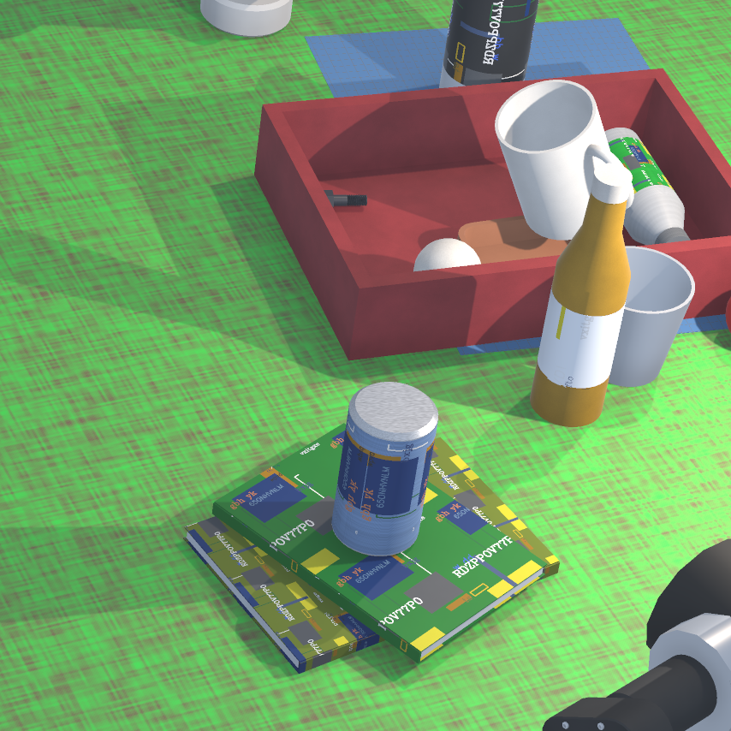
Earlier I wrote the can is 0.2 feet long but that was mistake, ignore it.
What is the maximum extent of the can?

roughly 0.4 feet

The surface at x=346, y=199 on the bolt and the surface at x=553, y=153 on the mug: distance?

roughly 0.7 feet

